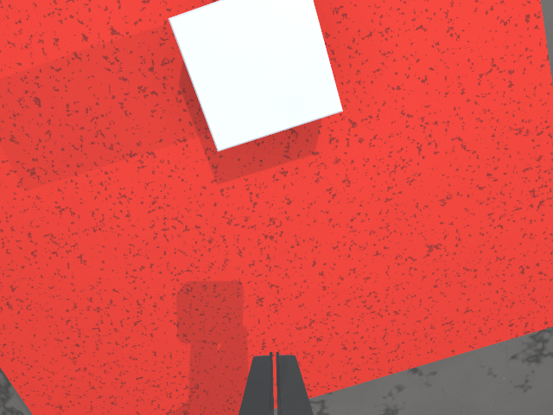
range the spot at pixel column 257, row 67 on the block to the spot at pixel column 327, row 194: 9.5 centimetres
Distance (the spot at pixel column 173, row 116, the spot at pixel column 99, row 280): 10.6 centimetres
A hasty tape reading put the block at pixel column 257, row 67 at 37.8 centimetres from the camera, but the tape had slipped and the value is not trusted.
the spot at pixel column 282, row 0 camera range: 17.4 centimetres
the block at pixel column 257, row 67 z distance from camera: 18.2 centimetres
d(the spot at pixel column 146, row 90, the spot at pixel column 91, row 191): 6.3 centimetres
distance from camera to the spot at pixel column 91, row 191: 25.3 centimetres
